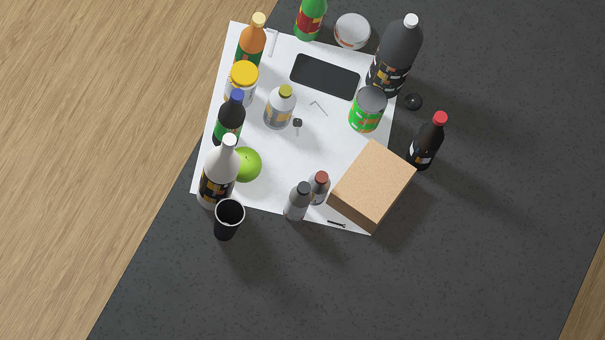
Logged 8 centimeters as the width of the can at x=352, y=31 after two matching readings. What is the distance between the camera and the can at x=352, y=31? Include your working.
Physical size ≈ 8.0 cm (from the question)
Endpoints: (335, 24), (369, 38)
Size in pixels = √((369 - 335)² + (38 - 24)²) = 37 px
Focal length ≈ 1810 px
Depth = focal length × physical size / size in pixels = 1810 × 8.0 / 37 = 391.4 cm
